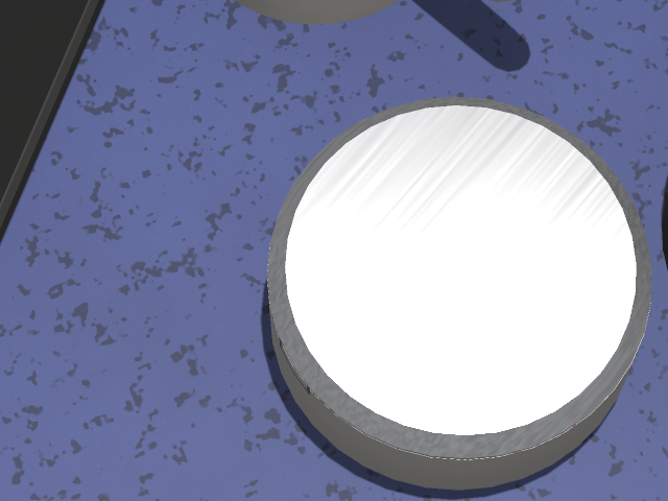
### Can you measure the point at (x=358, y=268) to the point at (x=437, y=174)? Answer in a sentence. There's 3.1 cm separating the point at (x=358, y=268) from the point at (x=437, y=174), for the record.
I'll go with the given 3.1 cm.

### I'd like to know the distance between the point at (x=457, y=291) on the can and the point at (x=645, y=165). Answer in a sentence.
I get 8.1 cm.

